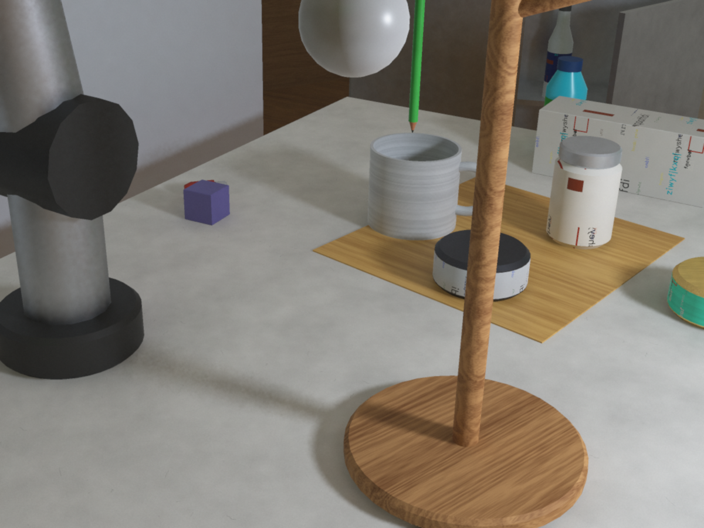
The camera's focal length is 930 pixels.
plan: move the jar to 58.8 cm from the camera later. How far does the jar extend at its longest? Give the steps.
Depth ≈ 90.6 cm
Edge pixels: (575, 248), (593, 137)
Apparent size = sqrt((593 - 575)^2 + (248 - 137)^2) = 112 px
Actual size = depth * apparent size / focal length = 90.6 * 112 / 930 = 10.9 cm
